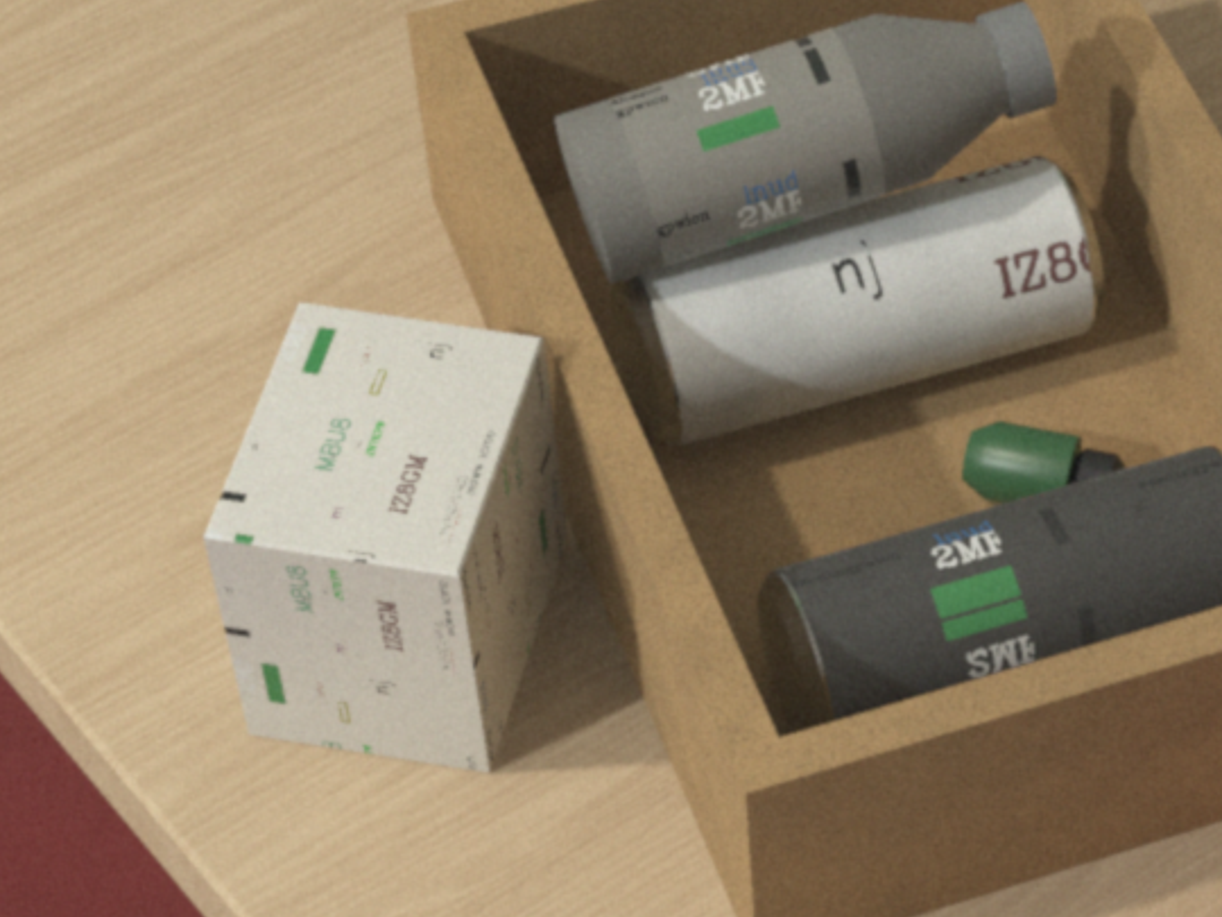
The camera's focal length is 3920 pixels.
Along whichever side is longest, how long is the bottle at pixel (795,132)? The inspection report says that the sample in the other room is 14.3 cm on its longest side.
13.8 cm

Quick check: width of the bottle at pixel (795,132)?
4.7 cm

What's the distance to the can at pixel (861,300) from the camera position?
109.8 cm

